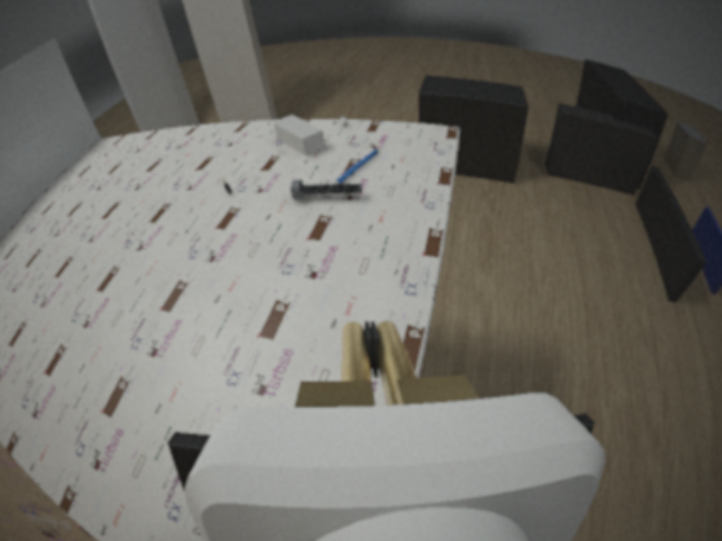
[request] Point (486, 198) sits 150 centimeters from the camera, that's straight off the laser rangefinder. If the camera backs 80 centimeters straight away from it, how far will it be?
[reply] 230 centimeters.
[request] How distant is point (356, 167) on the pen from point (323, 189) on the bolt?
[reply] 7.4 centimeters.
